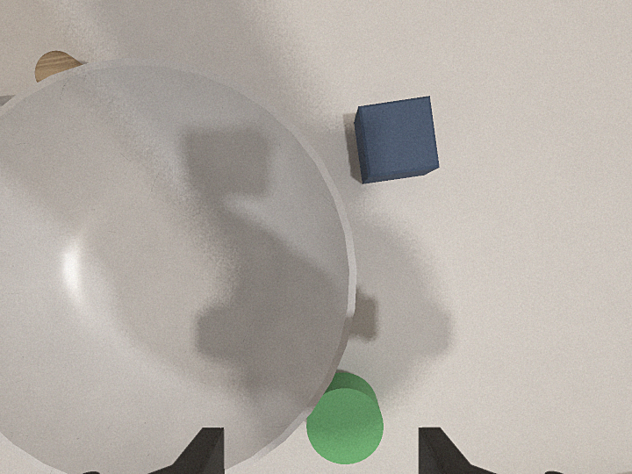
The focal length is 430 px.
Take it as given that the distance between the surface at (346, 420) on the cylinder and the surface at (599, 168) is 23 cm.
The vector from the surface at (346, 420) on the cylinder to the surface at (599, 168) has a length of 23 cm.
